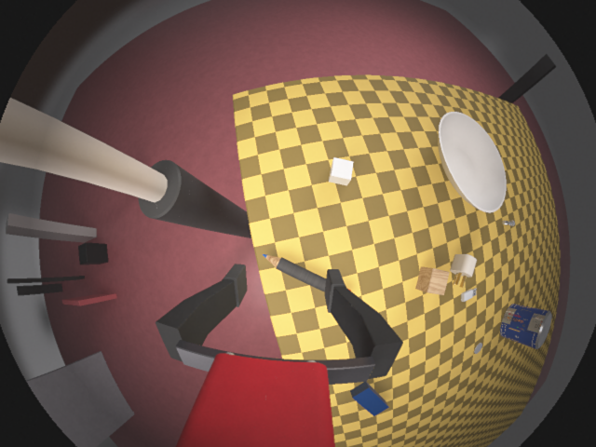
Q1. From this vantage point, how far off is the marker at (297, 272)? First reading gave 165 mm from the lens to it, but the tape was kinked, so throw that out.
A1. approximately 216 mm

